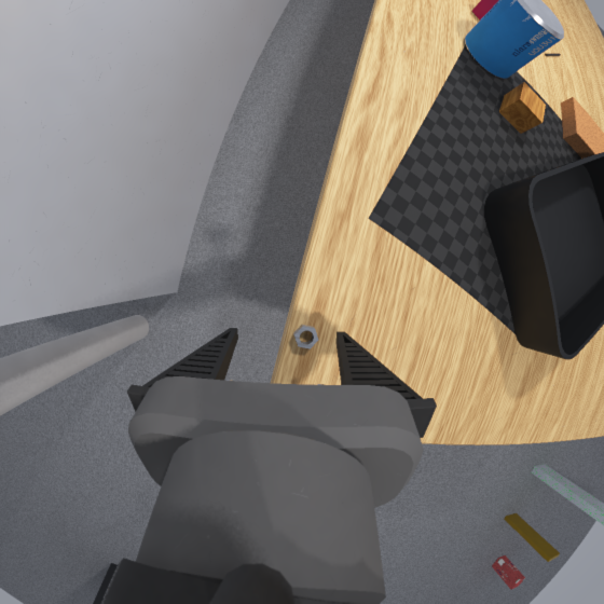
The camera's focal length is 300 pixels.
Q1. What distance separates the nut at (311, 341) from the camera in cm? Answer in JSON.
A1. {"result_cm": 22.4}

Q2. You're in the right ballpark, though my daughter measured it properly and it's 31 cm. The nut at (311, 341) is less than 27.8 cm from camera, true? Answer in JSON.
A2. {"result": false}

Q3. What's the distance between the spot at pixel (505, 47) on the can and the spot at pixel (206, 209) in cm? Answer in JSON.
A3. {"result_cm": 133.7}

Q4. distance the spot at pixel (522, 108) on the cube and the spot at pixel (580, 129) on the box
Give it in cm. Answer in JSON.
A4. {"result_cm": 19.7}

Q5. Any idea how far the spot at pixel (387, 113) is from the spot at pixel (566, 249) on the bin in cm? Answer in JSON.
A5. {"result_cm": 36.9}

